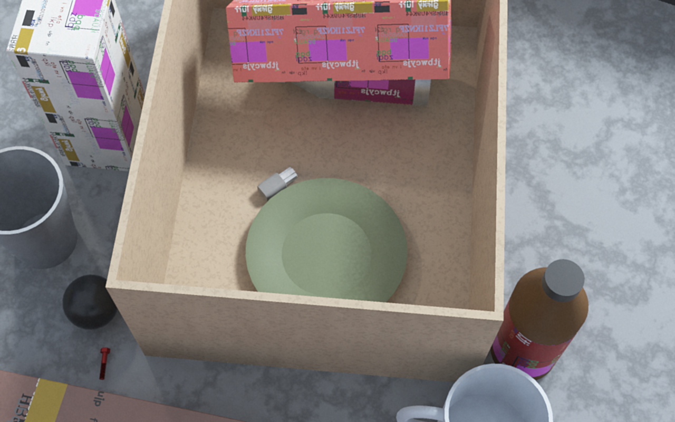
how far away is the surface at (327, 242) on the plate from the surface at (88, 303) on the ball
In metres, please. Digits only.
0.228

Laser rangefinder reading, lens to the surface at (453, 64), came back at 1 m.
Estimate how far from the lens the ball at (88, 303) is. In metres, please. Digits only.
0.837

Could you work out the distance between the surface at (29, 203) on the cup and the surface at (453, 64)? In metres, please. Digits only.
0.443

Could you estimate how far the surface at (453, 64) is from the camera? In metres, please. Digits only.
1

